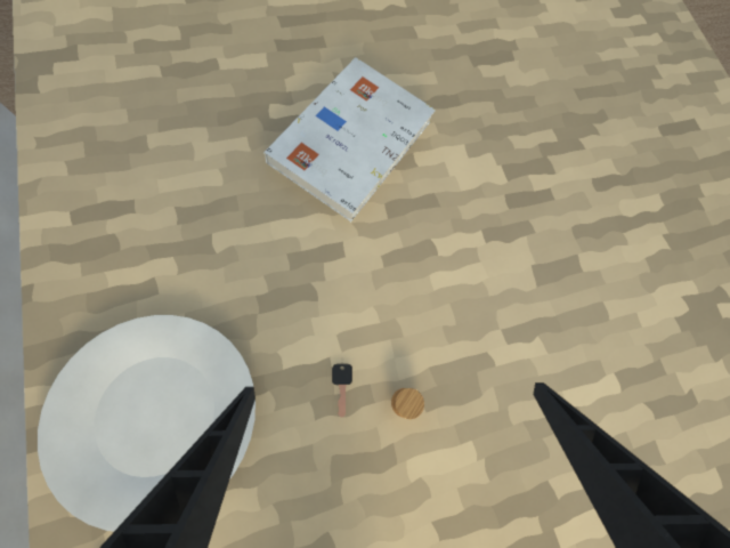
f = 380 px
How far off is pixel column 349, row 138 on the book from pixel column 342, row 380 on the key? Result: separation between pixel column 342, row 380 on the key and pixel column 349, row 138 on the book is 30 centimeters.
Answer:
30 centimeters
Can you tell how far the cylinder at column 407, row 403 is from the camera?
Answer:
roughly 40.3 centimeters
